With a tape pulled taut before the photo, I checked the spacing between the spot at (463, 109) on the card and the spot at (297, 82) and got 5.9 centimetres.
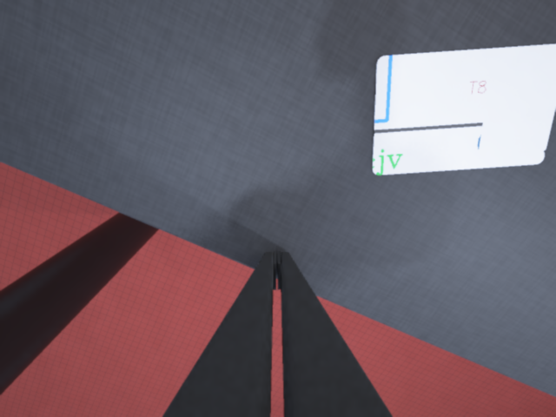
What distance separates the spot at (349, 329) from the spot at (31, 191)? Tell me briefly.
Straight line: 79.6 centimetres.
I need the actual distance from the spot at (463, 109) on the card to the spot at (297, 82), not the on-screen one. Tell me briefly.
5.9 centimetres
